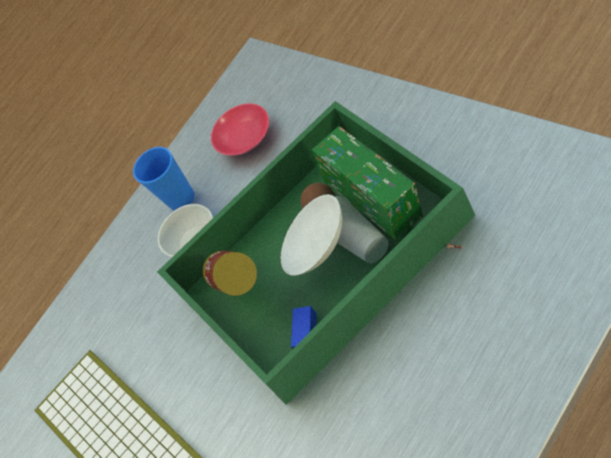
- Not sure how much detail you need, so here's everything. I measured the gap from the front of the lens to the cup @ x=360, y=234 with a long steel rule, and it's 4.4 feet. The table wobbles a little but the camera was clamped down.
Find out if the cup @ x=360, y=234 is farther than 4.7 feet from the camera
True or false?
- False
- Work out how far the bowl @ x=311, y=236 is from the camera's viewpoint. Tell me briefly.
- Depth: 4.5 feet.
